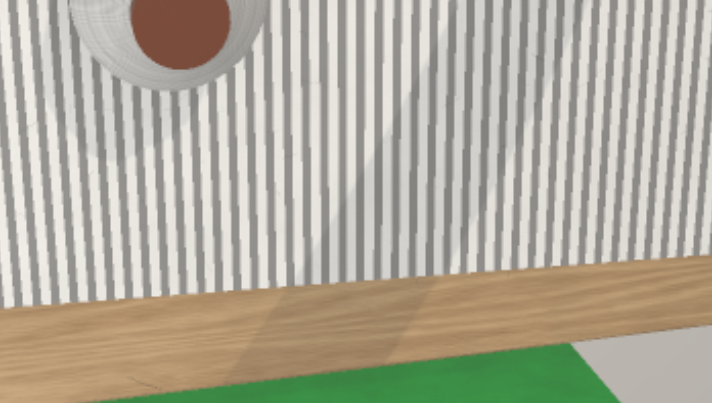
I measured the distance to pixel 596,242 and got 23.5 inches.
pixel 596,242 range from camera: 23.5 inches
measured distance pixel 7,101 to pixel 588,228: 9.9 inches
